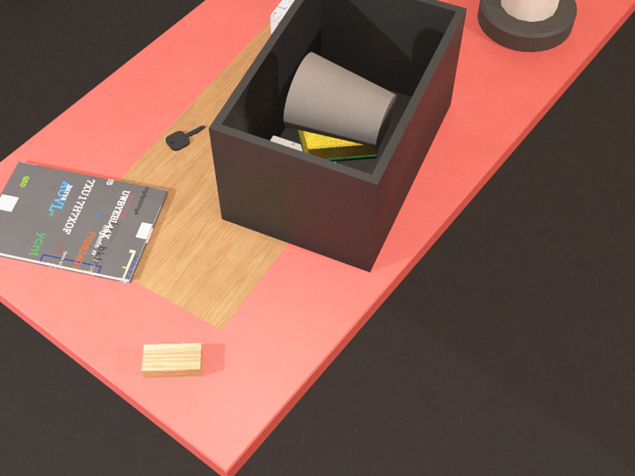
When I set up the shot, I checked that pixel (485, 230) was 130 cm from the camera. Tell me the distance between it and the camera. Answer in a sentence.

That's given as 130 cm.

